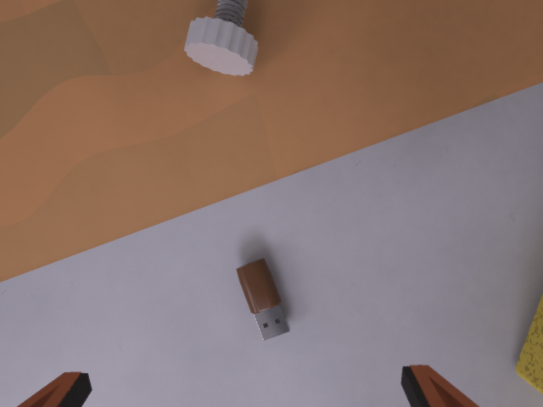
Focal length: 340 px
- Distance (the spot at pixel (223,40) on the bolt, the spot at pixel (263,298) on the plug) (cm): 10.2
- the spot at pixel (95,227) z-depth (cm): 16.1
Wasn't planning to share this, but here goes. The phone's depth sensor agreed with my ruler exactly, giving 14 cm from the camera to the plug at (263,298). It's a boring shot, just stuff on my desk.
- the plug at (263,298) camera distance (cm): 14
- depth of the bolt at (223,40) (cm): 12.8
